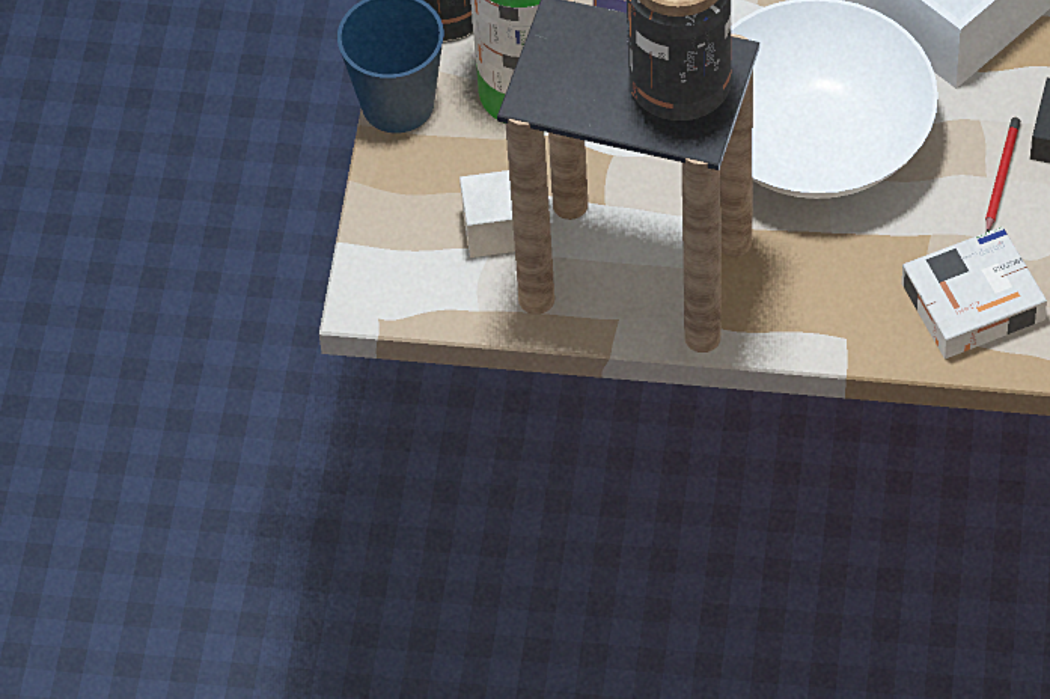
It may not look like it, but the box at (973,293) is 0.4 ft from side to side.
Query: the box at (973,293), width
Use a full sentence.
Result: Measured across, the box at (973,293) comes to 0.4 ft.
